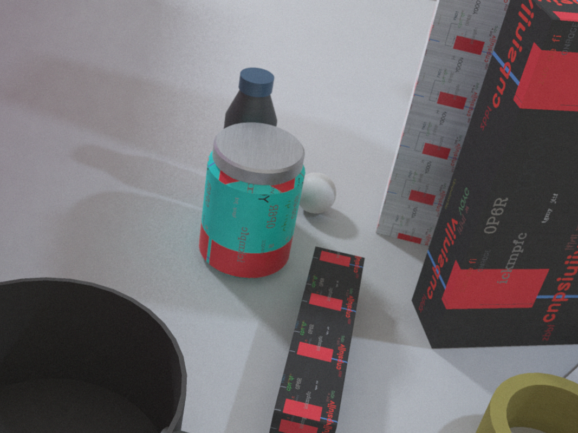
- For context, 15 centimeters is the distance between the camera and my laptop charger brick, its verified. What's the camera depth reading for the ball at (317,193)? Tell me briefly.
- Roughly 74.7 centimeters from the viewpoint.
